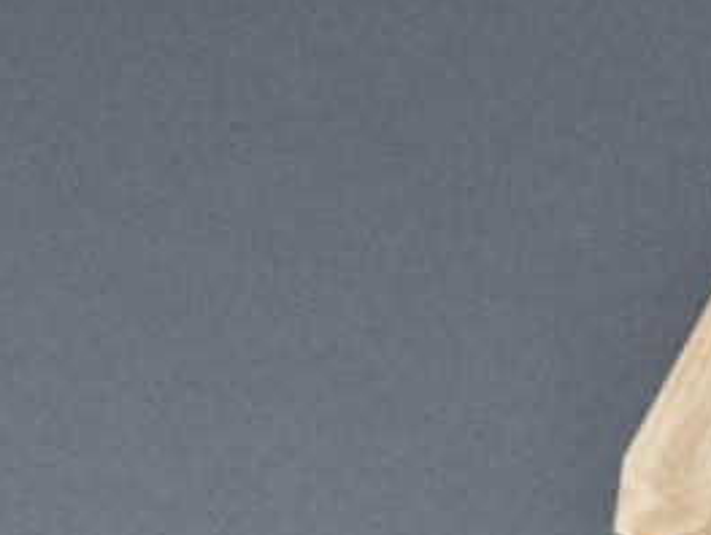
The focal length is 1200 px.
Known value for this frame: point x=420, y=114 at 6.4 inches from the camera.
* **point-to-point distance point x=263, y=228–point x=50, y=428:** 1.5 inches.
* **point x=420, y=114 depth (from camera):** 6.4 inches.
